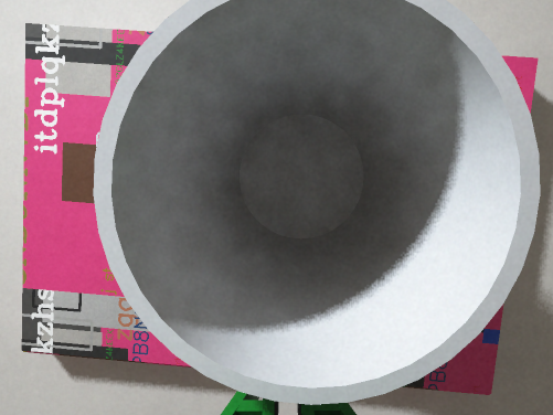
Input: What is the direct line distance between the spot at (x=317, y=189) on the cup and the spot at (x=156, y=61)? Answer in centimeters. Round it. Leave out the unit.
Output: 9
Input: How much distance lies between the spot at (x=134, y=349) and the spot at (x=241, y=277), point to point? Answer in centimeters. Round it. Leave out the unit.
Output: 8
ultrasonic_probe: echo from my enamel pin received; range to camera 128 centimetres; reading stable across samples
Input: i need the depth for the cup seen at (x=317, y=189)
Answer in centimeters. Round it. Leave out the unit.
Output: 15
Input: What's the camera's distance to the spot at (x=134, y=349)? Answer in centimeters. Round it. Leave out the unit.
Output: 16
